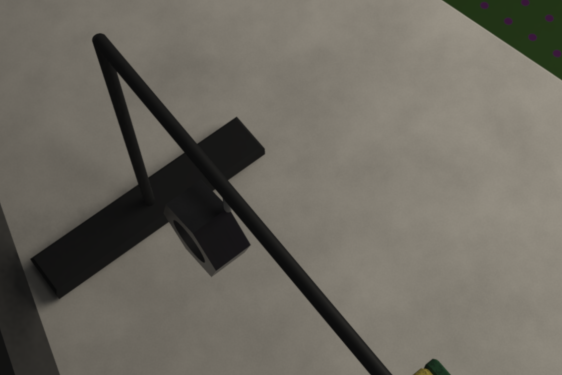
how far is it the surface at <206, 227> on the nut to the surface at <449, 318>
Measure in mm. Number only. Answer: 223
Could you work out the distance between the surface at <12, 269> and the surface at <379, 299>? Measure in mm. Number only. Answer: 219
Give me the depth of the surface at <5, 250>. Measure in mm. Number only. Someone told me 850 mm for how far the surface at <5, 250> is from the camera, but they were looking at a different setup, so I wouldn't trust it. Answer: 601
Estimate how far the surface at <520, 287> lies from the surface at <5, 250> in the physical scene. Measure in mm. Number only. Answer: 309
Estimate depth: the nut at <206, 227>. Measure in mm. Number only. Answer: 476
